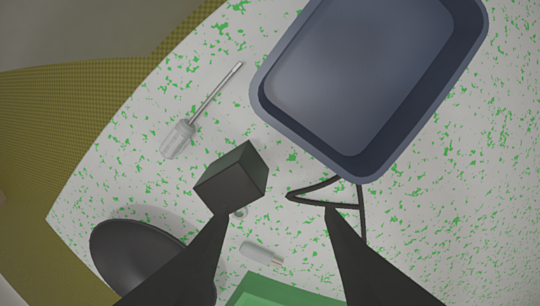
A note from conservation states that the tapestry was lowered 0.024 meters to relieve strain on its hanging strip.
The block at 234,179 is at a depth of 0.199 meters.
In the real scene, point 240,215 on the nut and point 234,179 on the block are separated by 0.085 meters, point to point.
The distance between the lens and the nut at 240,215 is 0.27 meters.
